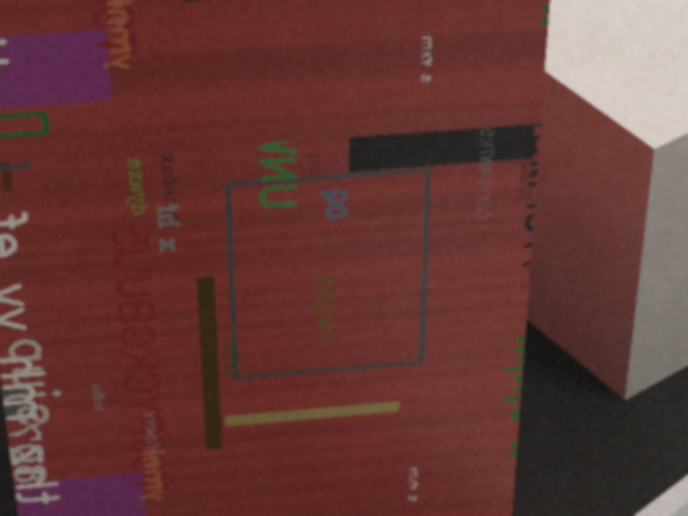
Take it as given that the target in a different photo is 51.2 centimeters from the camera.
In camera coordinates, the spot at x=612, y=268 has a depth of 39 centimeters.
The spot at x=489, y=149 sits 22.2 centimeters from the camera.
